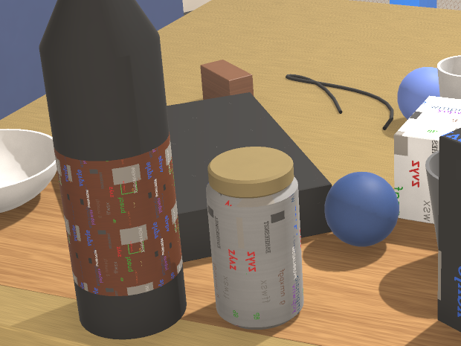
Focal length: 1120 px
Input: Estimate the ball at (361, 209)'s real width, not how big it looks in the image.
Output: 6.5 cm
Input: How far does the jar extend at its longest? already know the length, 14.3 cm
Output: 14.3 cm
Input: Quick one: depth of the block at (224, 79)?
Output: 127.4 cm
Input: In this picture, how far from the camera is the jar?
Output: 84 cm
